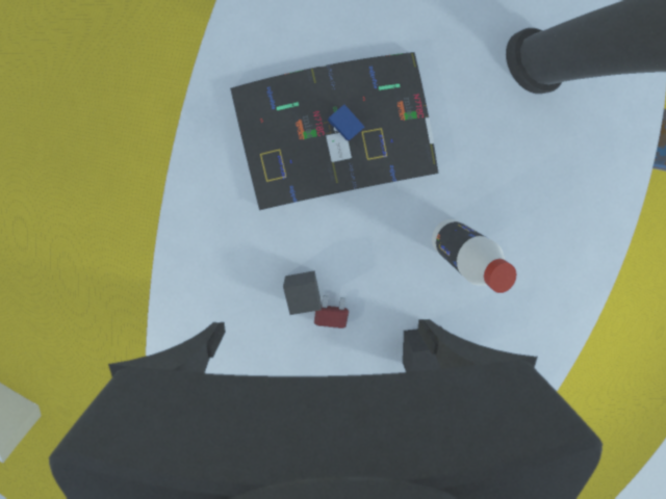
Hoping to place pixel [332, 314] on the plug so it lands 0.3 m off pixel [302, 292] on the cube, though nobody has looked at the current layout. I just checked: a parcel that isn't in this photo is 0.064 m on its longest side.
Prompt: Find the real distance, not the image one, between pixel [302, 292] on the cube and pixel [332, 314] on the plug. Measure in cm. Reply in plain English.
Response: The segment joining pixel [302, 292] on the cube and pixel [332, 314] on the plug has a length of 6 cm.

